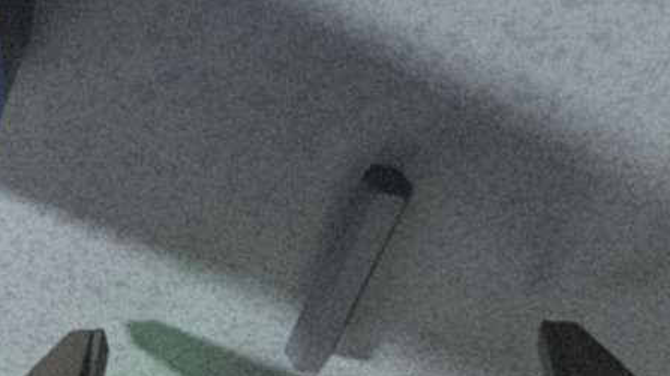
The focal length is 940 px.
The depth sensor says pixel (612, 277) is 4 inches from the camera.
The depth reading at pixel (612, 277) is 4 inches.
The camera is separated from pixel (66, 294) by 4 inches.
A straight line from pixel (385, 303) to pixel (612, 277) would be 1 inch long.
